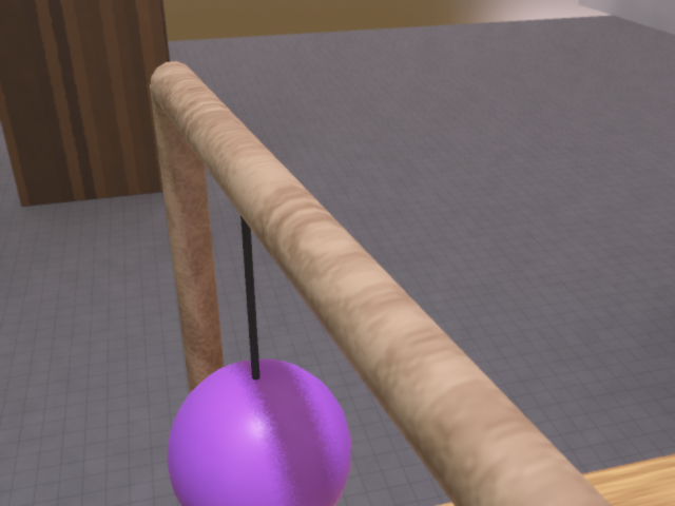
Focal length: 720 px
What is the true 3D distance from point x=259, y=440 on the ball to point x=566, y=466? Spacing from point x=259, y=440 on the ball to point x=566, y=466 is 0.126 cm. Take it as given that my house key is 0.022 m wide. It looks closer to 0.126 m, so I'd double-check that 0.126 cm.
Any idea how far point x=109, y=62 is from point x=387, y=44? 2.376 m
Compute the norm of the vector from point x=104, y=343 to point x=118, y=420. 0.297 m
